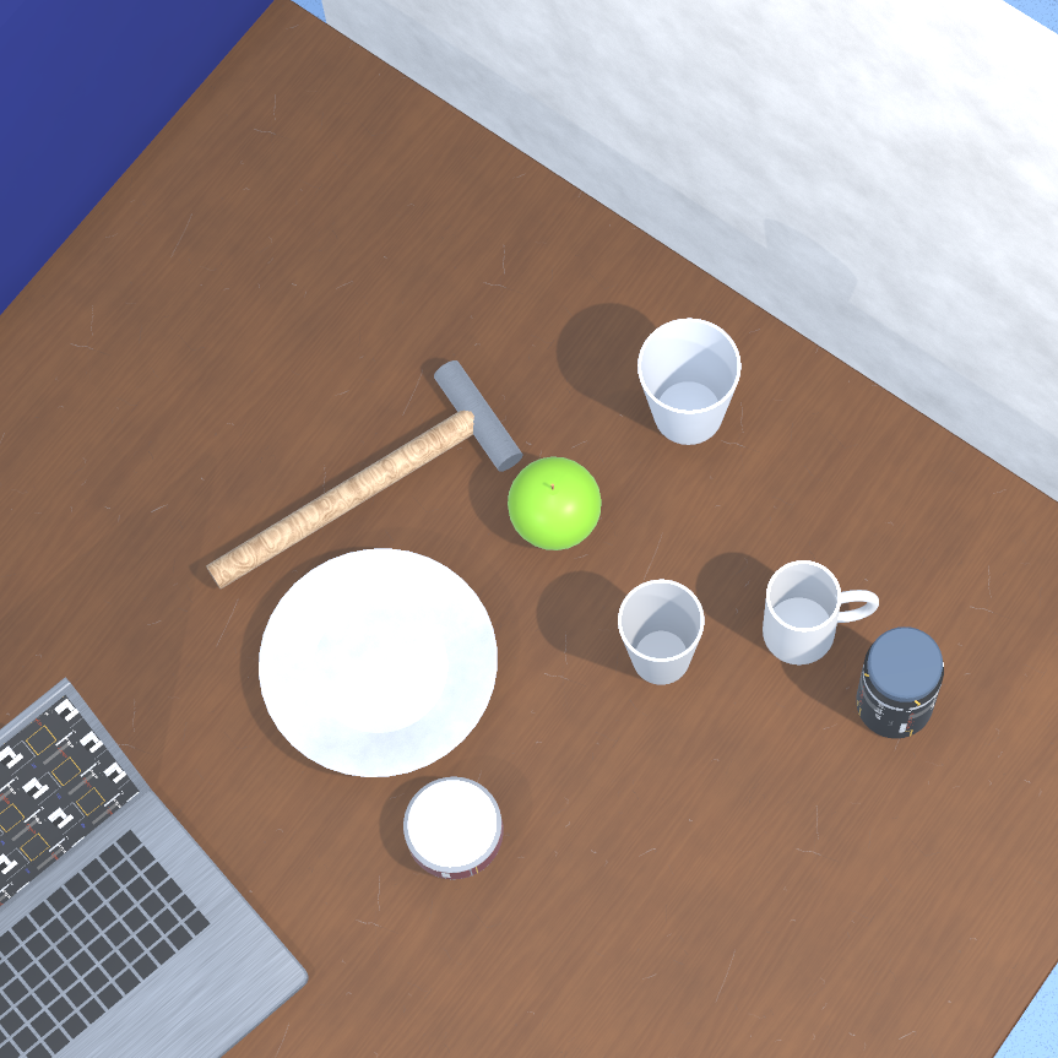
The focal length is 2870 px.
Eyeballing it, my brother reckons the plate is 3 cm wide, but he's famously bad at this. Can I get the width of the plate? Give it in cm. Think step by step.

Depth: about 254.7 cm
Edge pixels: (294, 746), (461, 579)
Apparent span = sqrt((461 - 294)^2 + (746 - 579)^2) = 236 px
True span = depth * apparent span / focal length = 254.7 * 236 / 2870 = 20.9 cm
